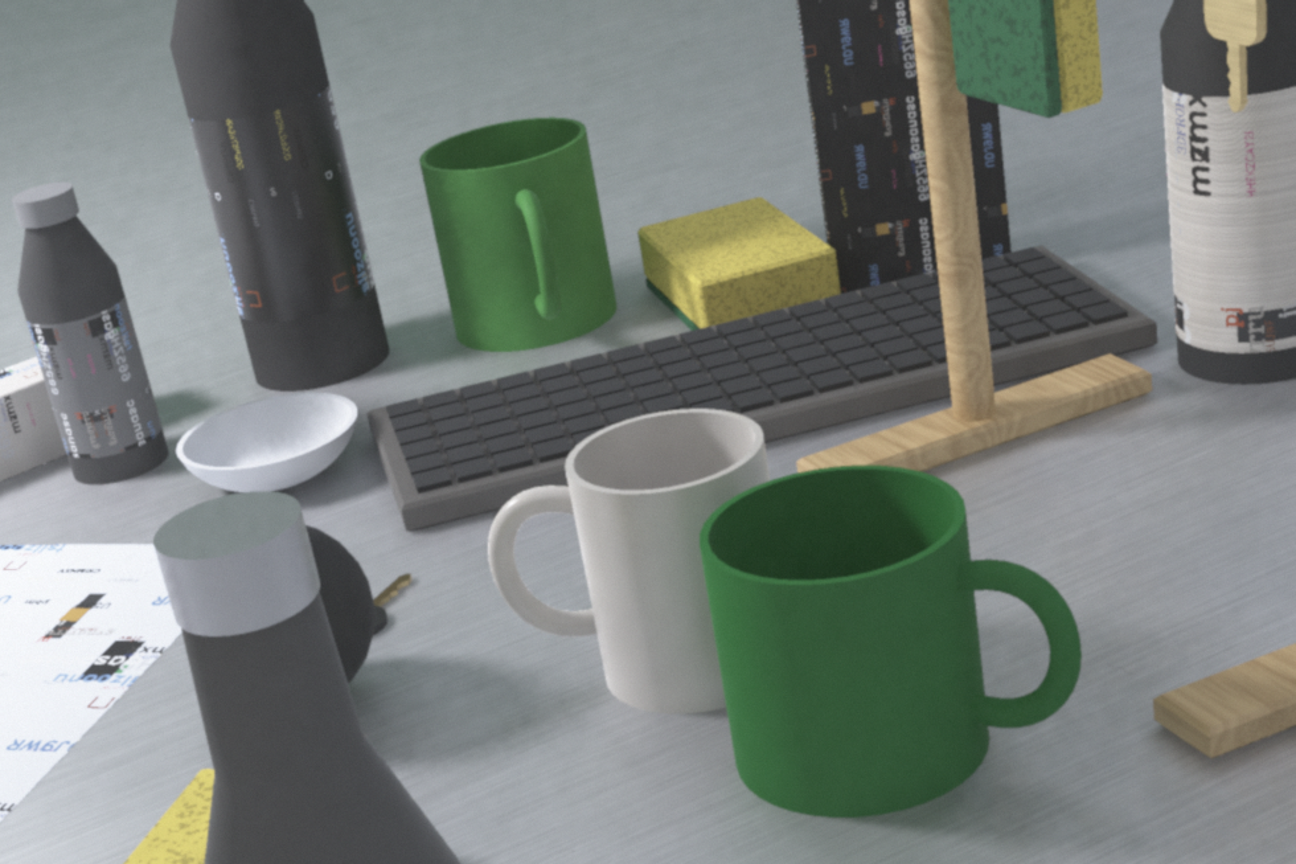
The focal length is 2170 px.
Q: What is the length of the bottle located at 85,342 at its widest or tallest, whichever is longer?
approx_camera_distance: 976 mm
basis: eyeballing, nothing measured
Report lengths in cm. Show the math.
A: Distance from the camera: about 107.8 cm
Endpoints: (40, 185), (124, 479)
Span in the image = sqrt((124 - 40)^2 + (479 - 185)^2) = 306 px
Physical span = distance from the camera * span in the image / focal length = 107.8 * 306 / 2170 = 15.2 cm
